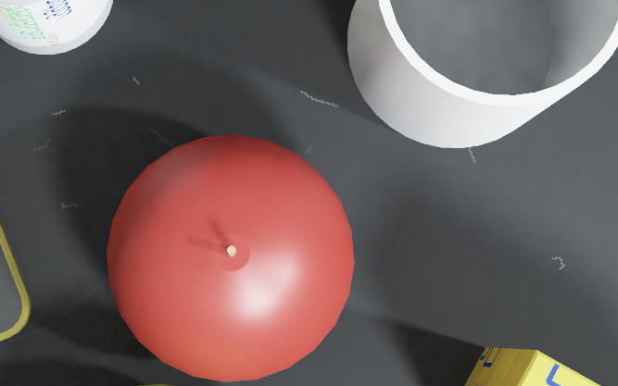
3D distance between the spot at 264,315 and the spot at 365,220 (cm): 8
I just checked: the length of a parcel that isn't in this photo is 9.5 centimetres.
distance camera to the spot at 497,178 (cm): 52.1
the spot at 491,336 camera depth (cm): 51.7
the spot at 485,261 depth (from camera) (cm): 51.9
